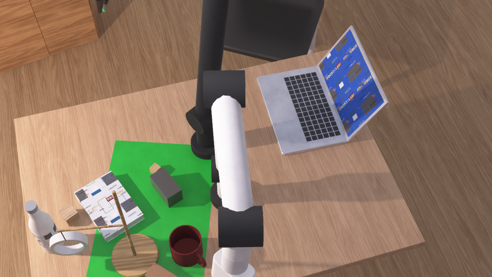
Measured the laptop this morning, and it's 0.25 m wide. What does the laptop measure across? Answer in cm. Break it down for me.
Actual size = 25.0 cm (from the question)
Answer: 25.0 cm
